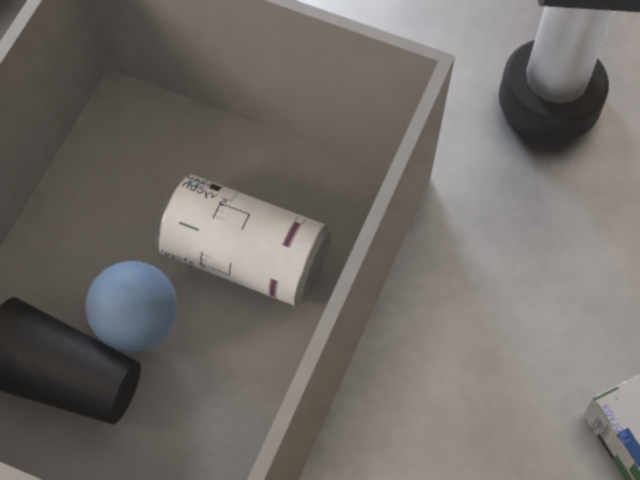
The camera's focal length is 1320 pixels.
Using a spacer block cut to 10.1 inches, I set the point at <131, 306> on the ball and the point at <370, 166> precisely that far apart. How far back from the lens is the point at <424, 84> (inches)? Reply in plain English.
The scene depth at the point at <424, 84> is 38 inches.
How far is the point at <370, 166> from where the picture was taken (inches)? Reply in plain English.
The z-distance from the camera to the point at <370, 166> is 42.8 inches.
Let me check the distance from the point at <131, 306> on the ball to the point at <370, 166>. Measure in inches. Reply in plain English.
Taking depth into account, the point at <131, 306> on the ball and the point at <370, 166> are 10.1 inches apart.
